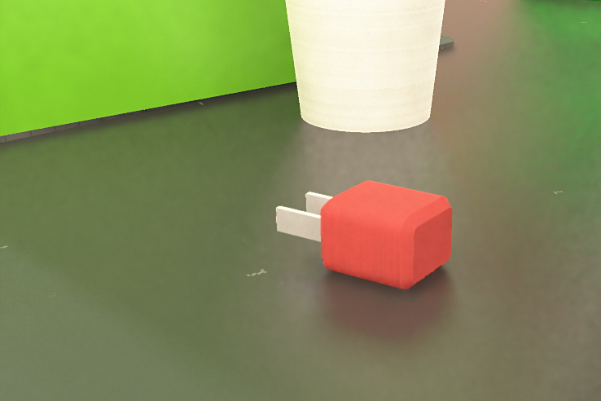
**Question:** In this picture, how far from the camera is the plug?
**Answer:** Approximately 9.8 inches.

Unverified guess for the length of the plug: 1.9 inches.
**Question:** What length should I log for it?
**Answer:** Approximately 1.8 inches.

